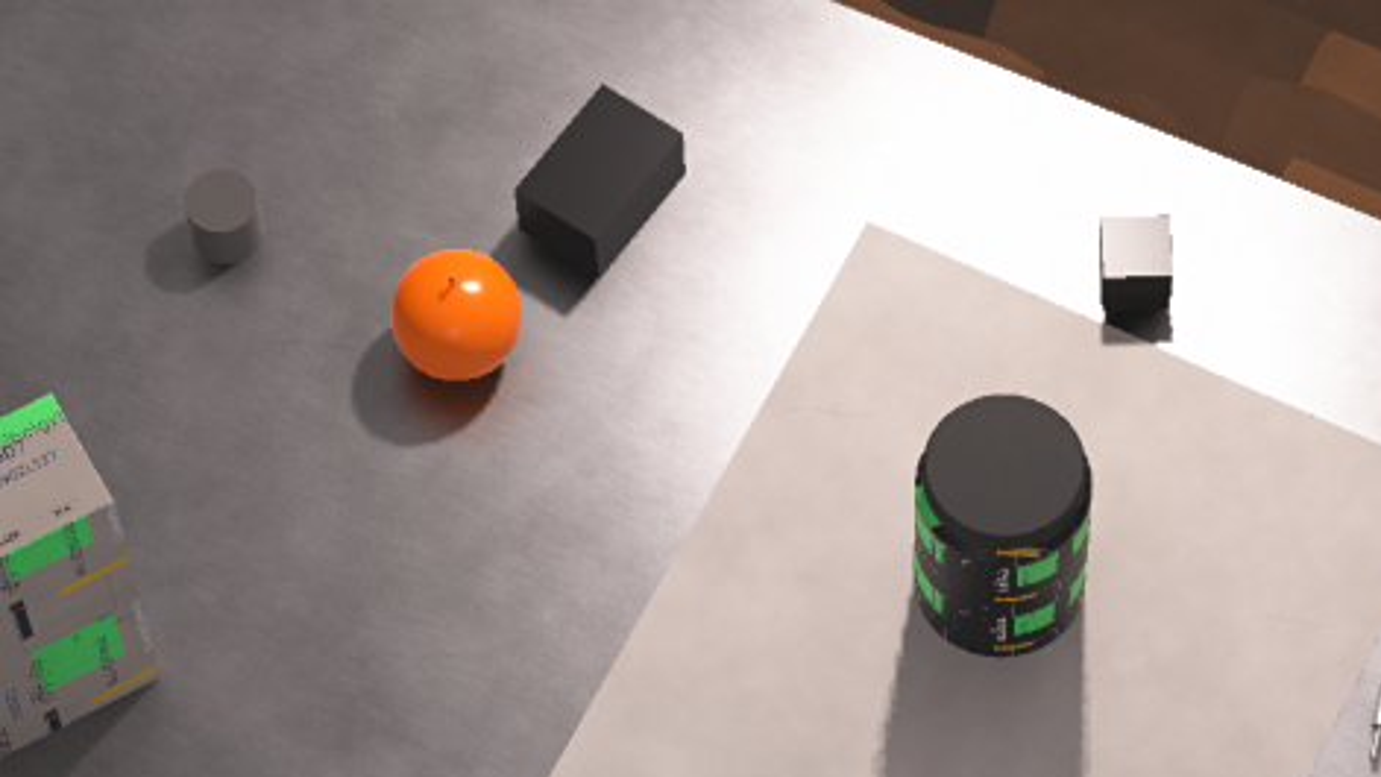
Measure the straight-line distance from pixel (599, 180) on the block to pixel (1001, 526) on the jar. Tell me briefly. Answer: 0.33 m
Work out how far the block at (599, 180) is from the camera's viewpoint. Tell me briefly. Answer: I'd estimate 3 m.
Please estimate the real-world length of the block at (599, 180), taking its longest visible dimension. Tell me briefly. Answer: Estimated 0.09 m.
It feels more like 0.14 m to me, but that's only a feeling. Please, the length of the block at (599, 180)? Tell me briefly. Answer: Maybe 0.09 m.
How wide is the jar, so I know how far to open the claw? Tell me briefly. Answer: Maybe 0.08 m.
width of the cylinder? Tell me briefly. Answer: Maybe 0.04 m.
